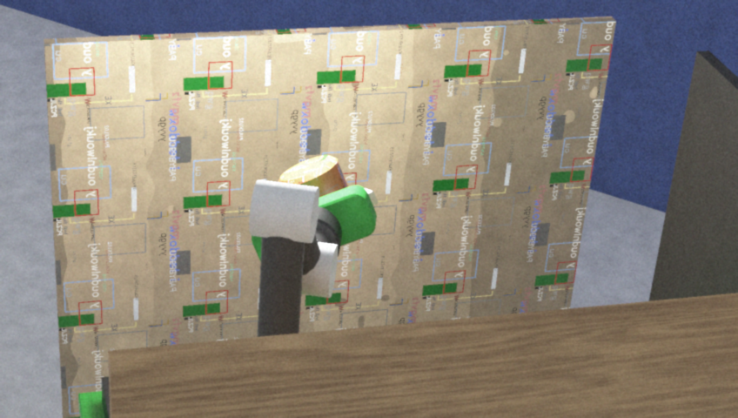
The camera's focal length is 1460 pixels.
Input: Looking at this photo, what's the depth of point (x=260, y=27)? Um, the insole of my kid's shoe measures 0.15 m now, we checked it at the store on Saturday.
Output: 4.78 m.
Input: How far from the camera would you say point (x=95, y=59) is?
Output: 2.25 m.
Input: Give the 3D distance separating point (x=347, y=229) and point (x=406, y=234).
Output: 0.76 m.
